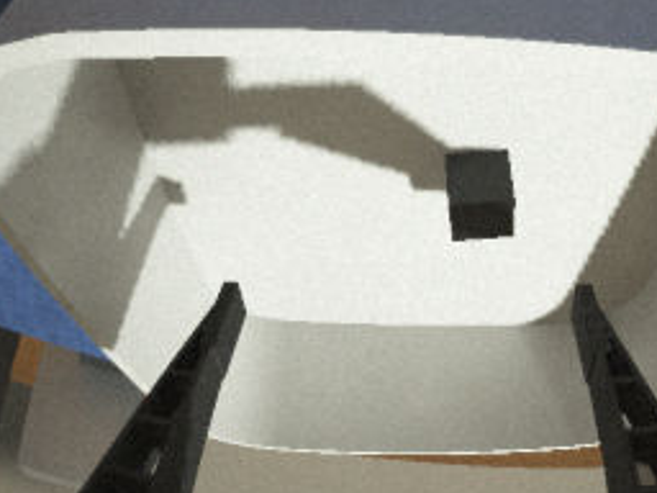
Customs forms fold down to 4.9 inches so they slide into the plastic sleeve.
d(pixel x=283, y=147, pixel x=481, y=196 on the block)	2.4 inches.
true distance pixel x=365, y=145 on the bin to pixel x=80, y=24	4.4 inches.
